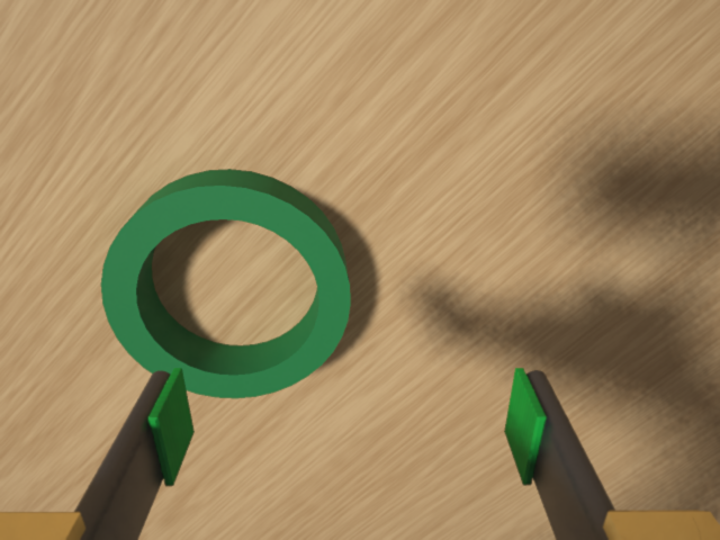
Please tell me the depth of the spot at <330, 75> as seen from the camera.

Close to 20.3cm.

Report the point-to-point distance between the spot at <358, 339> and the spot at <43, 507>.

About 20.9cm.

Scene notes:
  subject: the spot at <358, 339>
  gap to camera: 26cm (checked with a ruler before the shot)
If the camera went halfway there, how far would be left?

That comes to 13cm.

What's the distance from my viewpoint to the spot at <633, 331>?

It's 27.4cm away.

